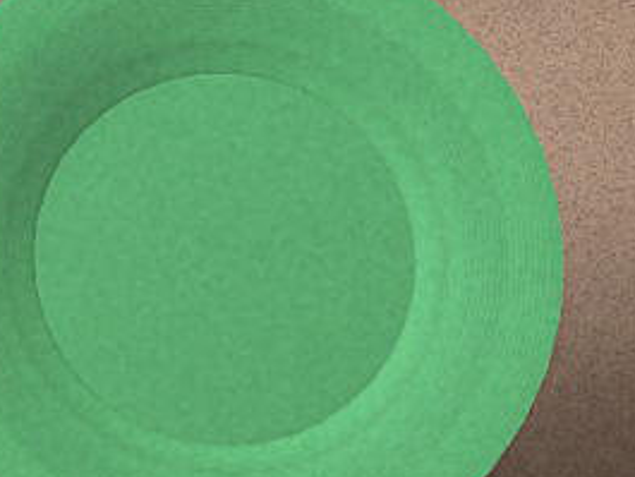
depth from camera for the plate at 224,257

71 centimeters

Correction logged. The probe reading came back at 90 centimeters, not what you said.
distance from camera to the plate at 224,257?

90 centimeters

